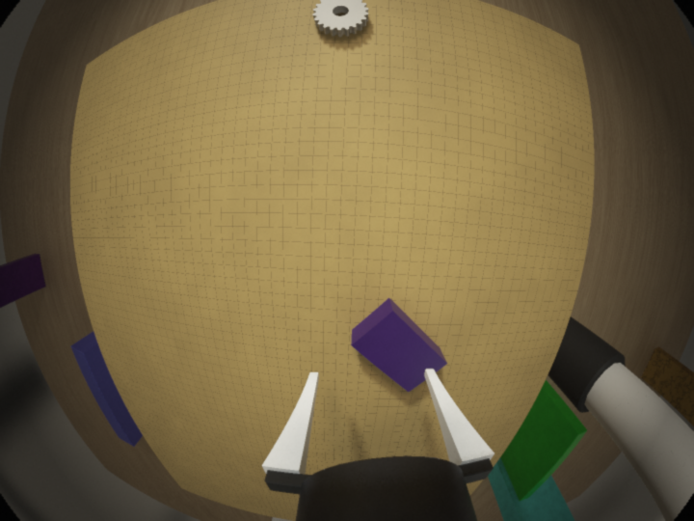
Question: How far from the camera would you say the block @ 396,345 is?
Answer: About 16.4 cm from the camera.

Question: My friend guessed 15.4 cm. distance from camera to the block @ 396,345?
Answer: It's roughly 16.4 cm from the lens.

